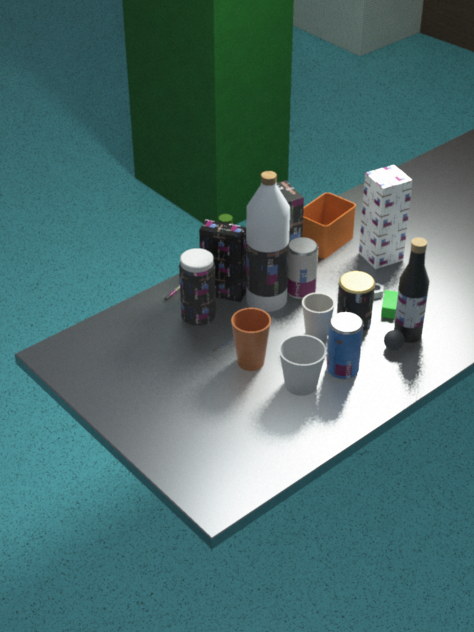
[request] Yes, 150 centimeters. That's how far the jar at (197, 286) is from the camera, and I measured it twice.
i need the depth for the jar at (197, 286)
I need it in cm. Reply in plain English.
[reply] The depth is 150 centimeters.
